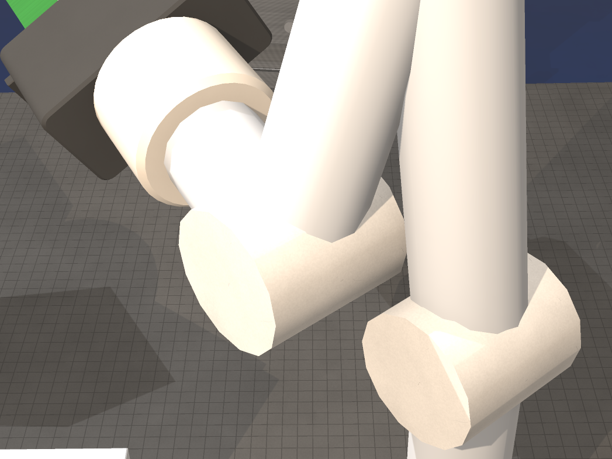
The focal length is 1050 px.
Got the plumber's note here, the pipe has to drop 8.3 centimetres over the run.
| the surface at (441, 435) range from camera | 41.7 centimetres |
